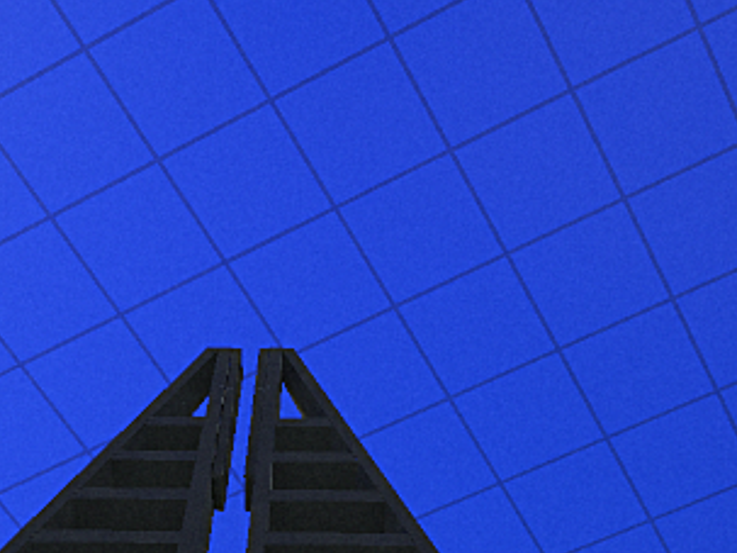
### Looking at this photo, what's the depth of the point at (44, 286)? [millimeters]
264 mm

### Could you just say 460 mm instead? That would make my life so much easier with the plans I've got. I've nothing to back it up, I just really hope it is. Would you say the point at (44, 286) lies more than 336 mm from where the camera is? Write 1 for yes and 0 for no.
0

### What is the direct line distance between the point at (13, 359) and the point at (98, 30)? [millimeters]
90 mm

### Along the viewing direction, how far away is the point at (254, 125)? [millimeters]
246 mm

